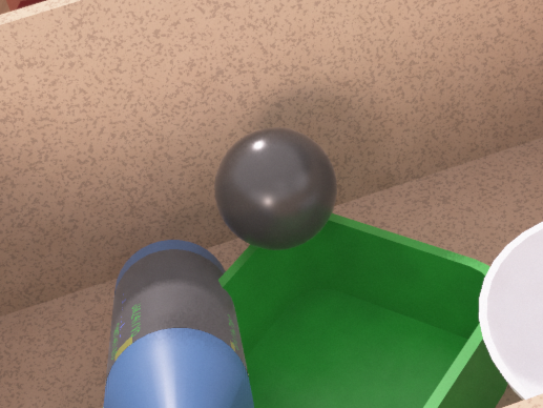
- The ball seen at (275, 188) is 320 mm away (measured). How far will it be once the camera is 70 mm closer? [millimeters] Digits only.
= 250
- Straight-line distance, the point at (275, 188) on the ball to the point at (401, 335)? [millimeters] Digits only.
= 77
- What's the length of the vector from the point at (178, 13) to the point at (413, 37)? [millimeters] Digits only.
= 90
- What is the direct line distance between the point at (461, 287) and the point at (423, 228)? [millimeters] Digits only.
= 66
